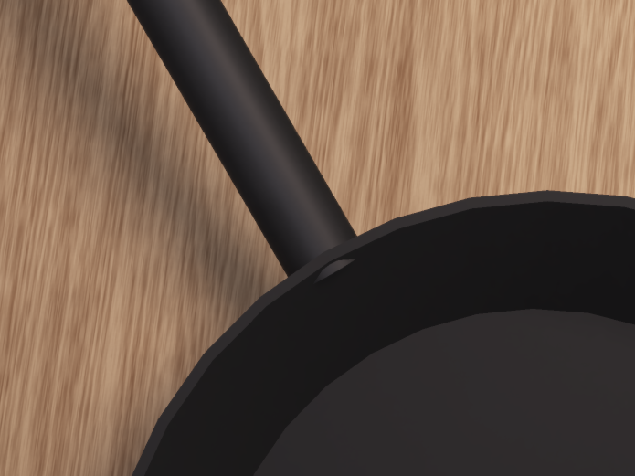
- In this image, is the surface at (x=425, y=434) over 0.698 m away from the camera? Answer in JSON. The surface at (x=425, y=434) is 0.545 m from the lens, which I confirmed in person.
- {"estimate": false}
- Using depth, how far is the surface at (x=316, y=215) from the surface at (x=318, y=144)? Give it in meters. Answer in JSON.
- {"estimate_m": 0.06}
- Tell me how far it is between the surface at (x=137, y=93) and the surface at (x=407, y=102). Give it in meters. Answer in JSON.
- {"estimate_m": 0.088}
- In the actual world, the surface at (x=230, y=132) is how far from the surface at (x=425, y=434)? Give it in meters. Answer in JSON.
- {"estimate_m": 0.116}
